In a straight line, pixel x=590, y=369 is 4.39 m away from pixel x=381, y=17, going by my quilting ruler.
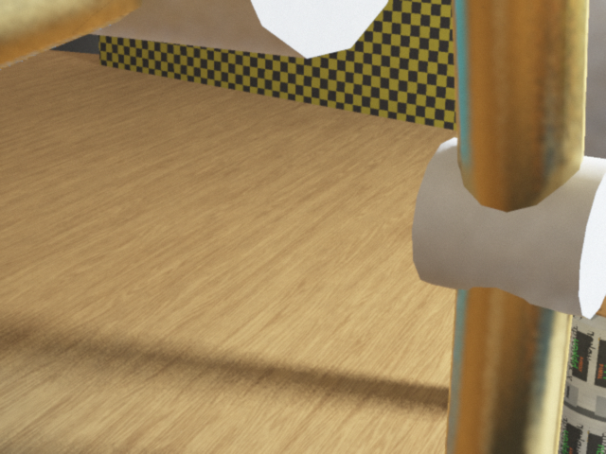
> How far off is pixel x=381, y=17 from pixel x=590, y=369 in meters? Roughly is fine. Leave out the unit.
4.39
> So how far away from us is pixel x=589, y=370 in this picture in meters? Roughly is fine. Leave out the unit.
0.61
